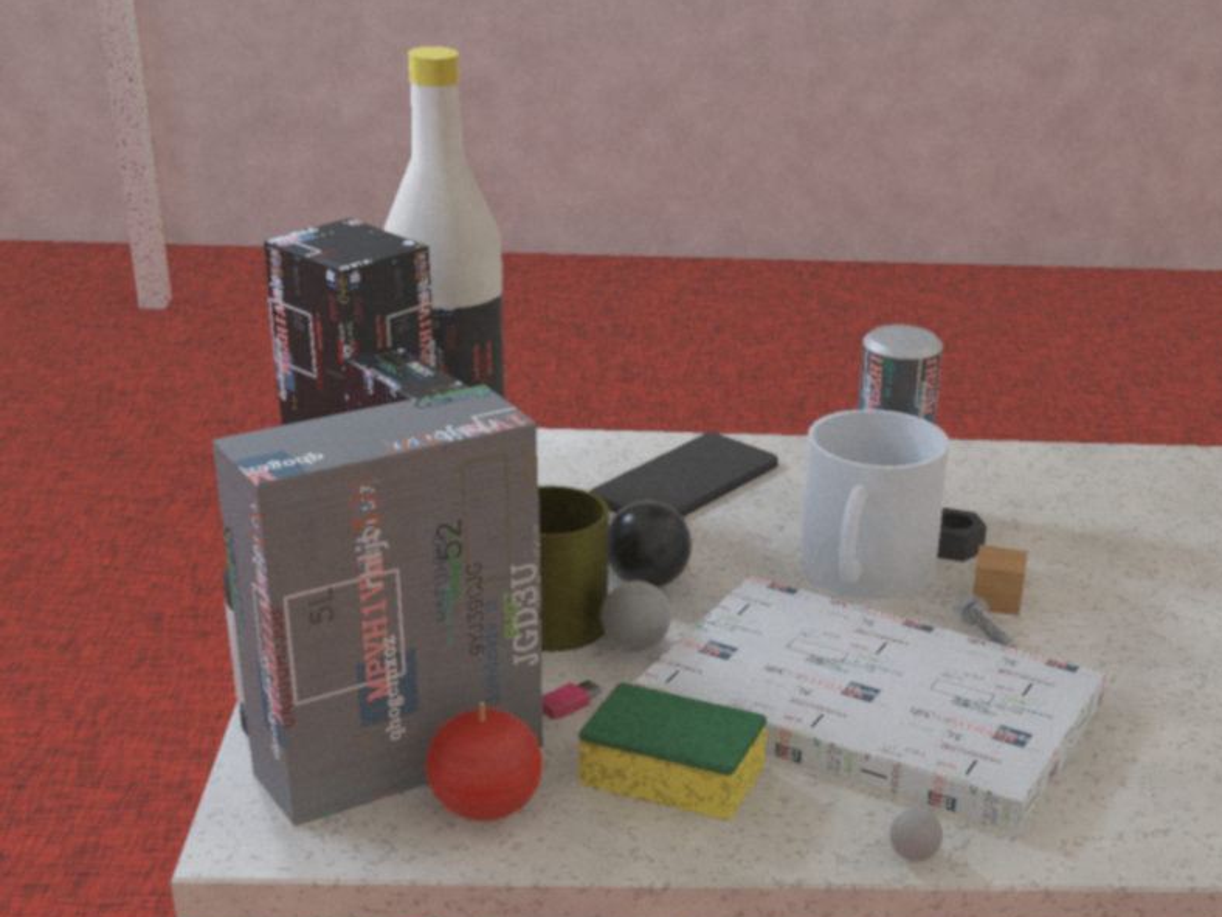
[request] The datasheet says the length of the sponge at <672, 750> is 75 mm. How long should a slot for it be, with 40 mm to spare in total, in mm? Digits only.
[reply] 115
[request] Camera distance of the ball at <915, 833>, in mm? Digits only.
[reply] 706
